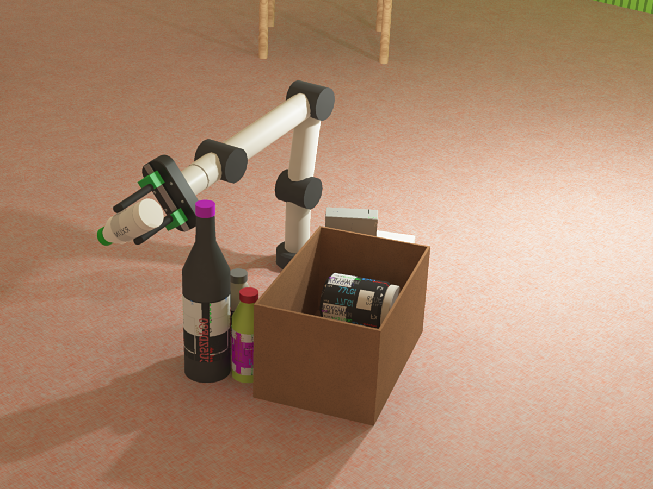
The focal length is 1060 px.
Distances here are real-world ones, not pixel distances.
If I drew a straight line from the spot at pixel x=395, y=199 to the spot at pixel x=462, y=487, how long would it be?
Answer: 1 meter
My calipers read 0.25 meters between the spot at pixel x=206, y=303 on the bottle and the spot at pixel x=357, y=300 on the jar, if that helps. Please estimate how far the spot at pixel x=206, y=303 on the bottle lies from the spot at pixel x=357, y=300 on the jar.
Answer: 0.25 meters
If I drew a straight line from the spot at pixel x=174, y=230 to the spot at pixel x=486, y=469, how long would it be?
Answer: 0.87 meters
